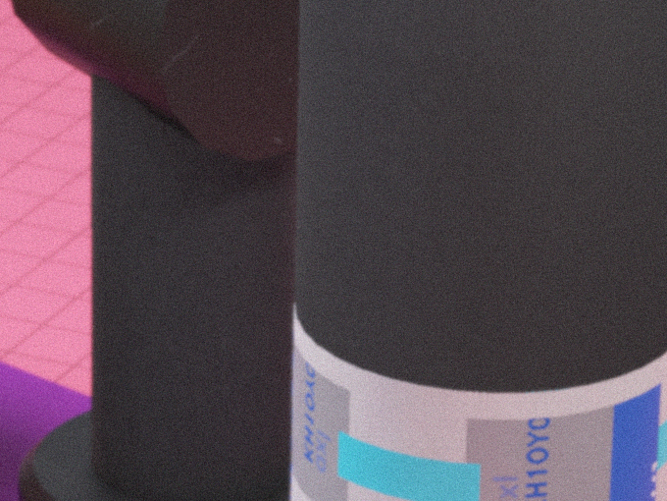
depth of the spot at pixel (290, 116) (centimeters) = 120.3
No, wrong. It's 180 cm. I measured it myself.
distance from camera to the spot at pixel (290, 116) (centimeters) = 180
